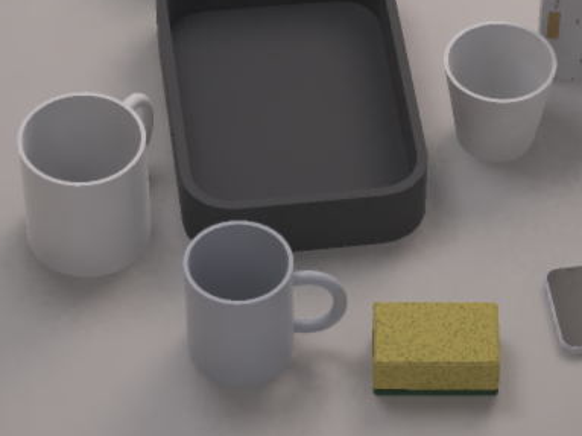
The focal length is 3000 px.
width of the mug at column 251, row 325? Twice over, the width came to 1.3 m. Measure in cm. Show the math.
1.3 m can't be right, so I'll go by the picture.
Depth ≈ 204.1 cm
Endpoints: (189, 246), (292, 349)
Span in pixels = √((292 - 189)² + (349 - 246)²) = 146 px
Physical span = depth · span in pixels / focal length = 204.1 · 146 / 3000 = 9.9 cm
